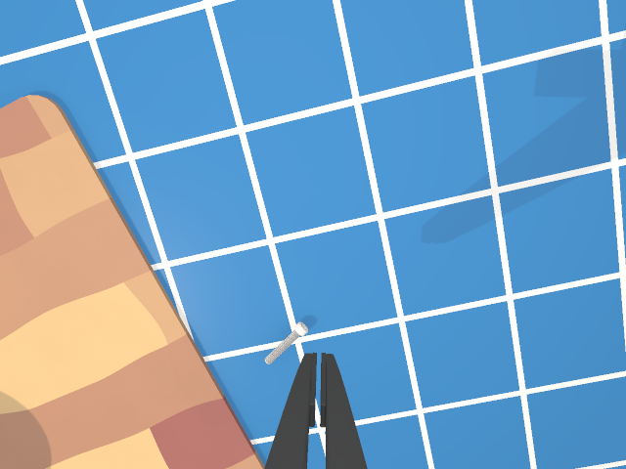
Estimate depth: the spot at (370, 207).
I'd estimate 0.18 meters.
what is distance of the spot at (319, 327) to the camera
It's 0.2 meters away.
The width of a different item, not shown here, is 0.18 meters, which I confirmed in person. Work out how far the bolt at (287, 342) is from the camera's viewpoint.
0.19 meters or so.
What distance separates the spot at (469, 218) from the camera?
Roughly 0.18 meters.
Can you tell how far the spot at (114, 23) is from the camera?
0.17 meters from the camera.
